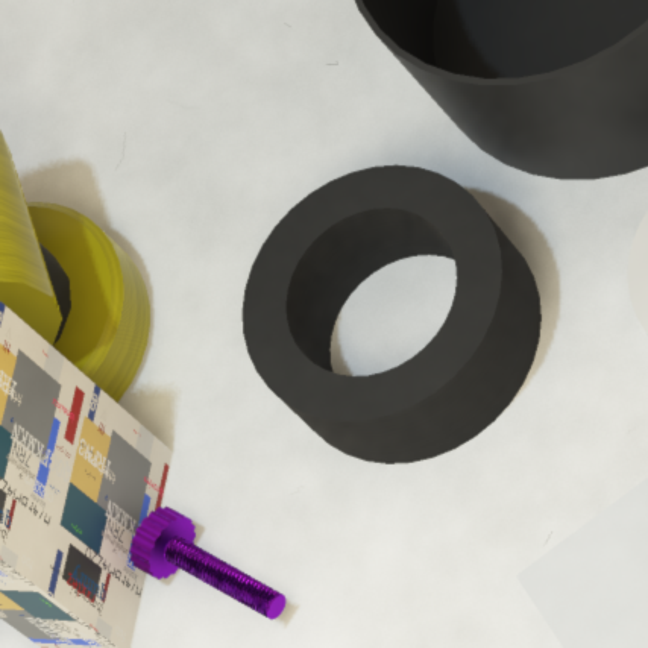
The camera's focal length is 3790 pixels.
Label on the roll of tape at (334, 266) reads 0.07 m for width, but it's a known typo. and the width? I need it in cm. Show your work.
Distance from the camera ≈ 158.5 cm
Edge pixels: (289, 210), (496, 418)
Size in the image = √((496 - 289)² + (418 - 210)²) = 293 px
Physical size = distance from the camera × size in the image / focal length = 158.5 × 293 / 3790 = 12.3 cm
